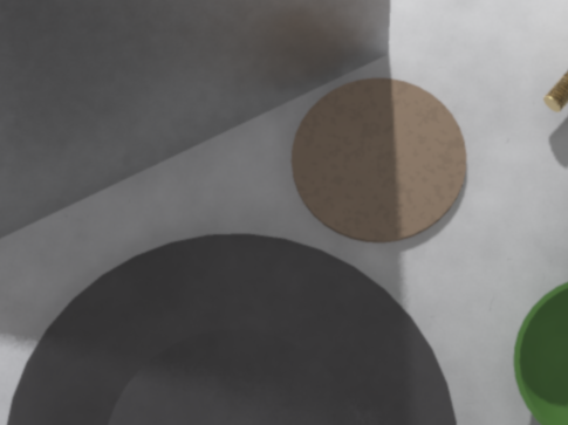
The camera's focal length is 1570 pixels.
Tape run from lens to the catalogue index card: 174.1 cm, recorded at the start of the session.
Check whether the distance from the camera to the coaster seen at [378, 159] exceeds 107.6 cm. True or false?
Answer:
False
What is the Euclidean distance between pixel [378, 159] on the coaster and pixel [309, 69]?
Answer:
About 6 cm
